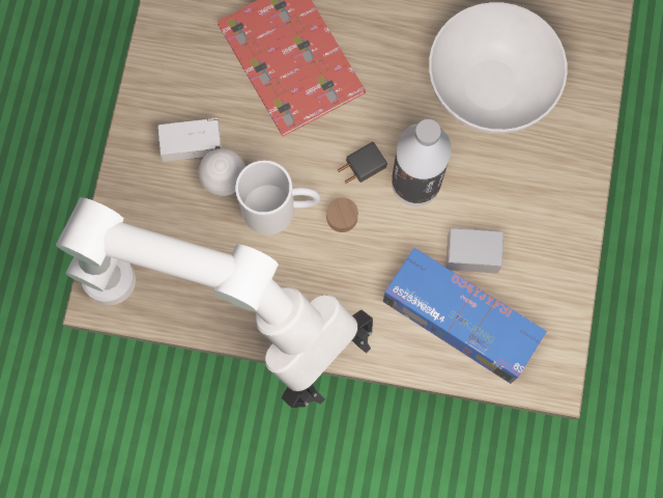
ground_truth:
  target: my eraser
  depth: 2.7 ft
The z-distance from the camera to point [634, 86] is 8 ft.
